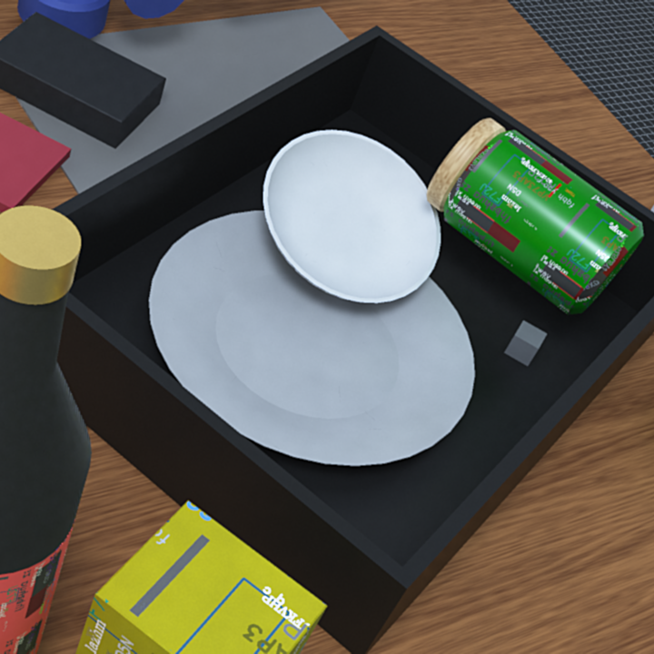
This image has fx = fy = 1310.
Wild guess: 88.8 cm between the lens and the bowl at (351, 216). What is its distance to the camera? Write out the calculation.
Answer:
Physical size ≈ 13.0 cm
Opposite edges: (282, 148), (419, 284)
Apparent size = √((419 − 282)² + (284 − 148)²) = 193 px
Distance = focal length × physical size ÷ apparent size = 1310 × 13.0 ÷ 193 = 88.2 cm
